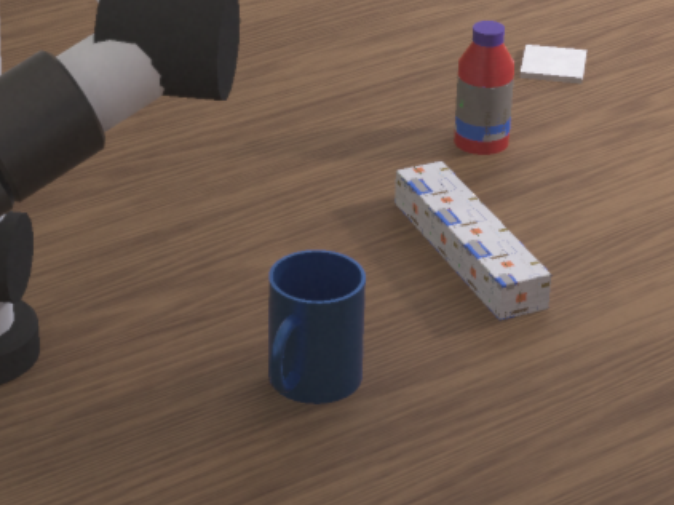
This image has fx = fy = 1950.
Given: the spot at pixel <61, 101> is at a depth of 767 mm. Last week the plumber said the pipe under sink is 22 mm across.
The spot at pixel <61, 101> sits 767 mm from the camera.
